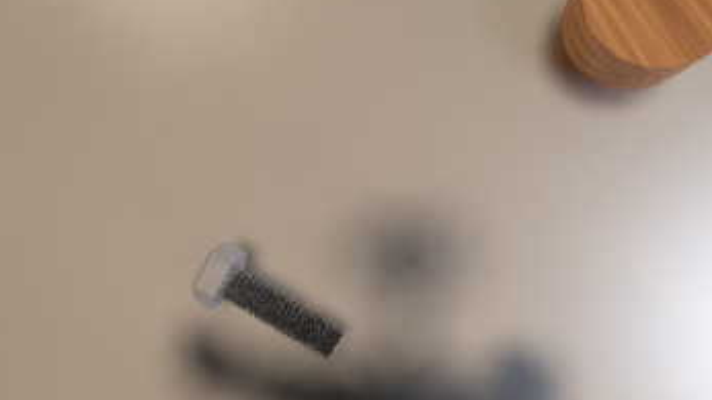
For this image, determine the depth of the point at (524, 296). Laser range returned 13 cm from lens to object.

13 cm.

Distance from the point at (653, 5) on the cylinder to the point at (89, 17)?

10.8 cm.

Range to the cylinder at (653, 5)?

11.7 cm.

